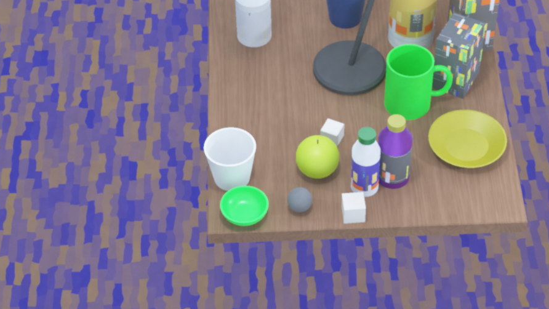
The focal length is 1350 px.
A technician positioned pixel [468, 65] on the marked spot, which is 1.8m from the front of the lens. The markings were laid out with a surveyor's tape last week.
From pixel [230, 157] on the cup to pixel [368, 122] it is 0.2m.
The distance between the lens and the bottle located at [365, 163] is 1.68m.
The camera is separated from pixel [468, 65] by 1.8m.
